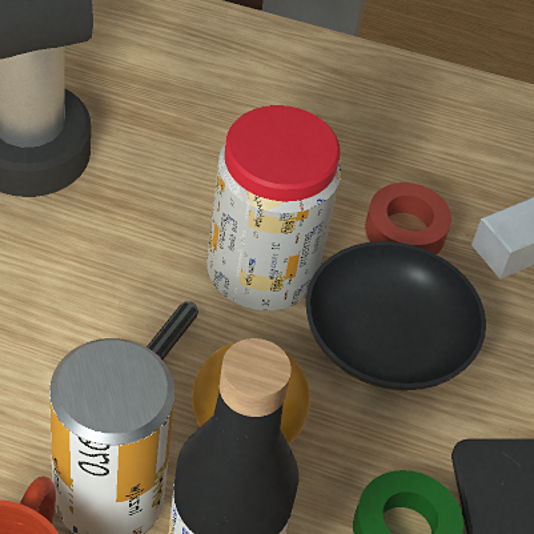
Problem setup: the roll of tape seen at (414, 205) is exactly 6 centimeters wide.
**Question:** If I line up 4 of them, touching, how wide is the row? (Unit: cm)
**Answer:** 24

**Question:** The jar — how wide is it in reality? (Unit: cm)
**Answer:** 7.8

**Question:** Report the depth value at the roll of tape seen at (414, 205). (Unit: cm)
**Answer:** 102.9

